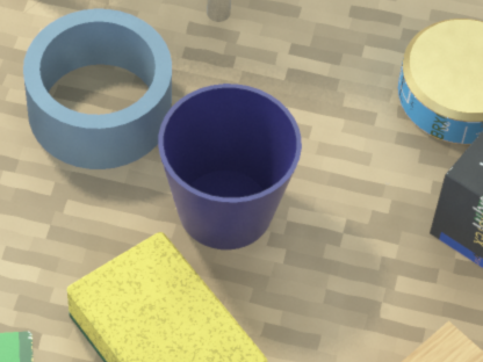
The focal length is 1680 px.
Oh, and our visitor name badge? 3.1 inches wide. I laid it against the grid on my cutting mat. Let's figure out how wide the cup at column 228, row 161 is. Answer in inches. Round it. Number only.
3
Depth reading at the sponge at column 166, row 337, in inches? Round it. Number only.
40
